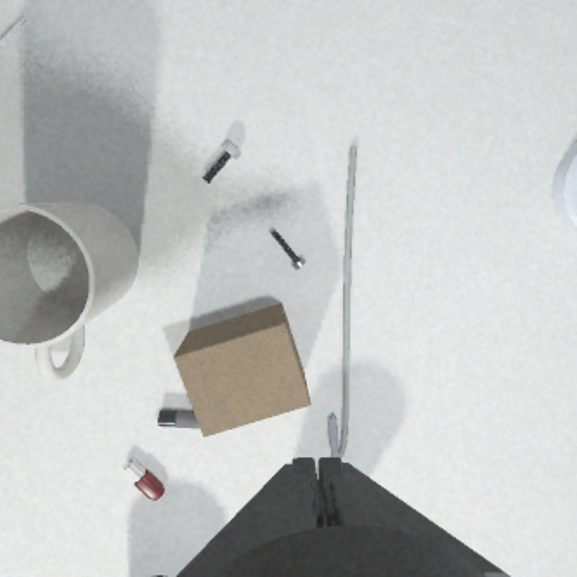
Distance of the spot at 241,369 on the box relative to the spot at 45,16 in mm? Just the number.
294
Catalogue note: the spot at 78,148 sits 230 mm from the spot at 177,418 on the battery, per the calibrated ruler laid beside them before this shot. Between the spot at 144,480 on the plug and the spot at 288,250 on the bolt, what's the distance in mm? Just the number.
233
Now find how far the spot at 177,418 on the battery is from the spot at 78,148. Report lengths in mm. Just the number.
230
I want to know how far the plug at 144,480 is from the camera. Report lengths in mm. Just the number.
408
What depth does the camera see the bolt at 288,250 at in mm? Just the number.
382
